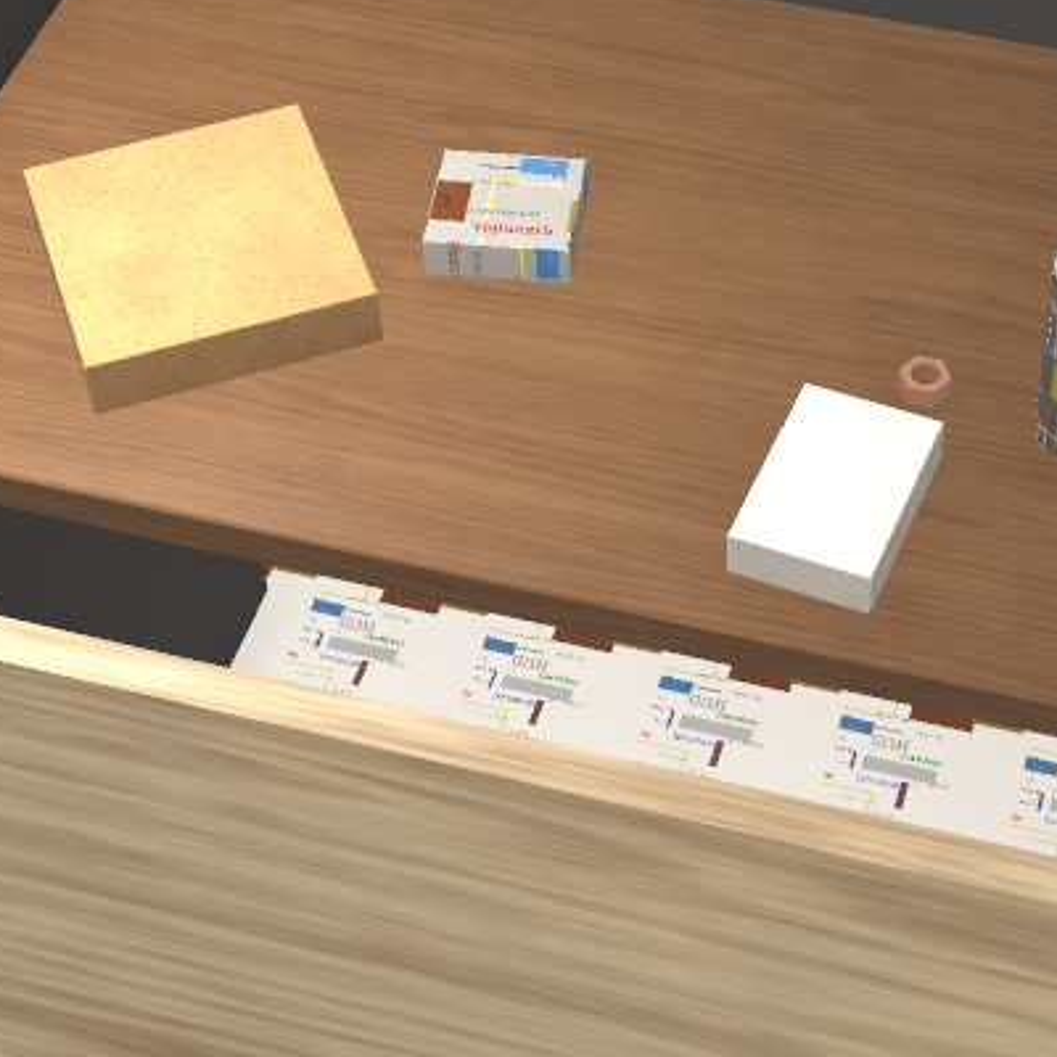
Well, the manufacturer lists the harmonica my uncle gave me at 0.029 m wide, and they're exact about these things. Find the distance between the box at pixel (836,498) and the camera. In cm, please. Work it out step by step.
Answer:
Actual size ≈ 8.6 cm
Endpoints: (765, 464), (907, 529)
Size in pixels = √((907 − 765)² + (529 − 464)²) = 156 px
Focal length ≈ 2850 px
Depth = focal length × actual size / size in pixels = 2850 × 8.6 / 156 = 157.1 cm
